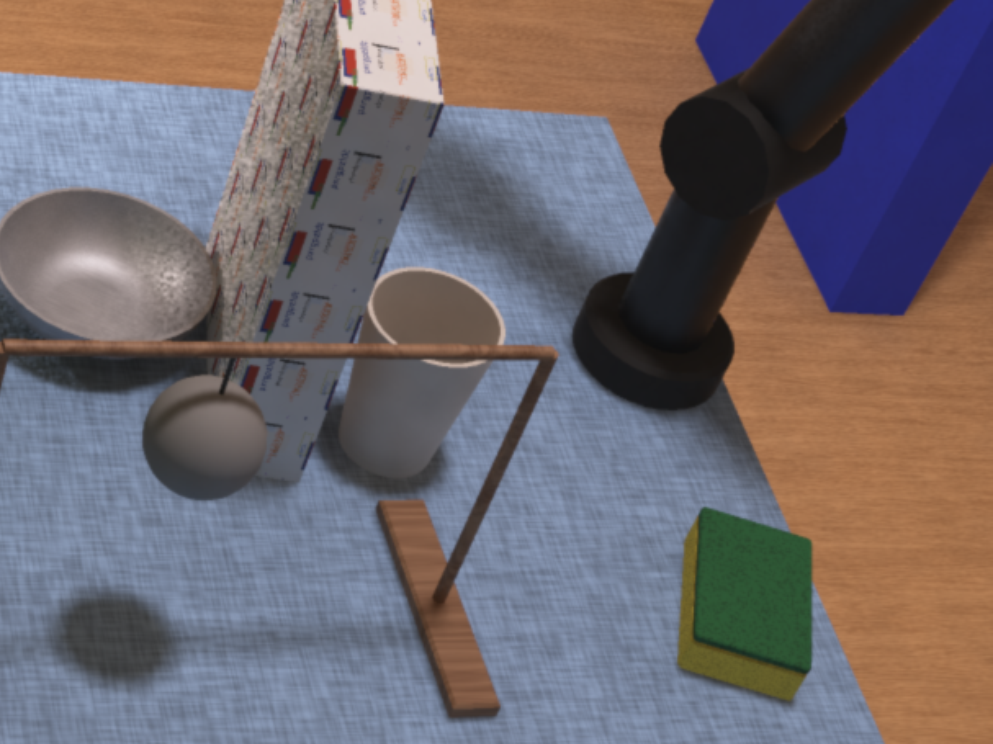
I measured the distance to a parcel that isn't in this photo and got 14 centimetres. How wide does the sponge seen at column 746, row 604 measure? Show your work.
Depth ~ 155.0 cm
Edge pixels: (680, 599), (809, 607)
Span in pixels = sqrt((809 - 680)**2 + (607 - 599)**2) = 129 px
Focal length ~ 2550 px
Physical span = depth * span in pixels / focal length = 155.0 * 129 / 2550 = 7.8 cm
